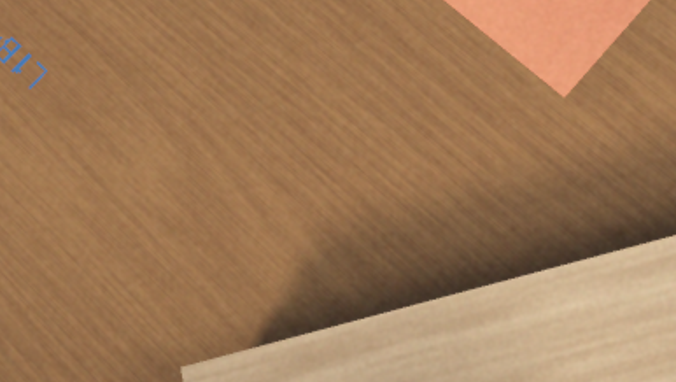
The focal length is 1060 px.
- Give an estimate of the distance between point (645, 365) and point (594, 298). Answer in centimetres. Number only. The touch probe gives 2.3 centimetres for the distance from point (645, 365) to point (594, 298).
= 2.3
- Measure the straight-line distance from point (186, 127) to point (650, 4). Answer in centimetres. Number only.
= 17.3
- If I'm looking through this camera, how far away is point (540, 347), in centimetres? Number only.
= 29.9
